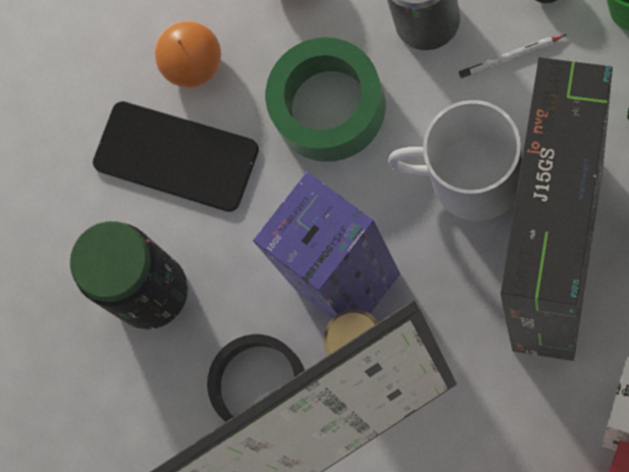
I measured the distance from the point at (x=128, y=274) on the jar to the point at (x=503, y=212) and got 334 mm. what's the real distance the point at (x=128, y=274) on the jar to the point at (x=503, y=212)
I get 334 mm.

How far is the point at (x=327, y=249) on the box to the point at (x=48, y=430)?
I get 362 mm.

